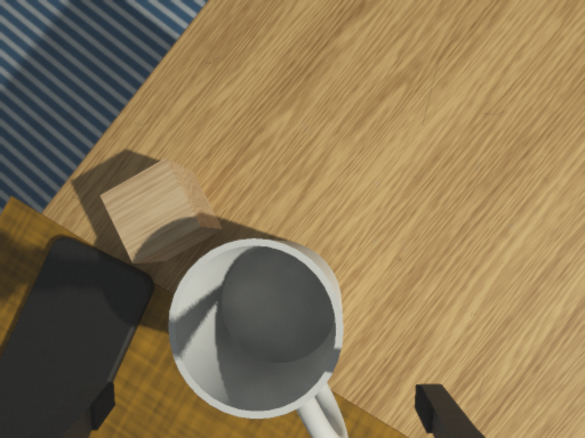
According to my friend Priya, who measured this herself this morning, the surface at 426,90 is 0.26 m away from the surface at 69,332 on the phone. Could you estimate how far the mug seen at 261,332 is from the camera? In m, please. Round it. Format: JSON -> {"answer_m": 0.24}
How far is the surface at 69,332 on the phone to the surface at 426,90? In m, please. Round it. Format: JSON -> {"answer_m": 0.26}
